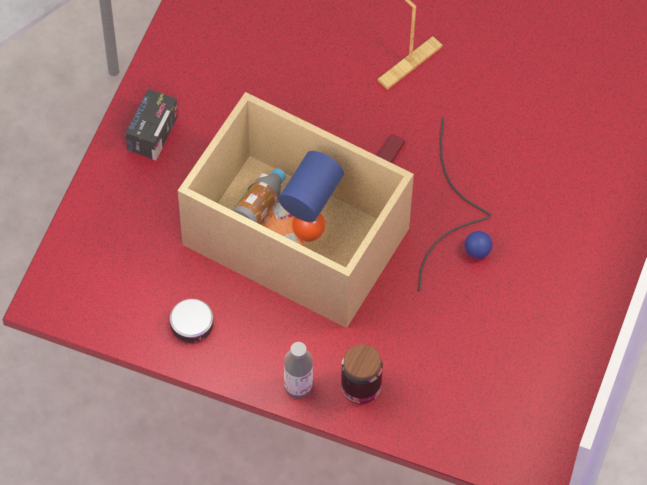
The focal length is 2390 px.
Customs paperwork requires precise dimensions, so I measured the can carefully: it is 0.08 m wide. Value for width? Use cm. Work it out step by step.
True span = 8.0 cm (as stated)
There's nothing to calculate: the width is 8.0 cm.
